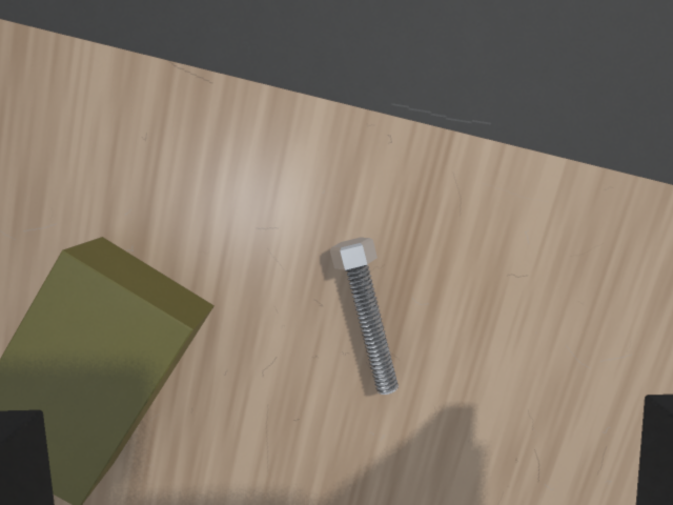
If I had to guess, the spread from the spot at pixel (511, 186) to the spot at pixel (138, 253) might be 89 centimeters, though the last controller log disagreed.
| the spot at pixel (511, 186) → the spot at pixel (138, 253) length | 9.5 centimeters |
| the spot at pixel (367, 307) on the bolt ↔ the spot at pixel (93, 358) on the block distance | 6.3 centimeters |
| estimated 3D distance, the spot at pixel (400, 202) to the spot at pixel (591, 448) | 8.6 centimeters |
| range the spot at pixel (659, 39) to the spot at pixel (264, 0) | 9.3 centimeters |
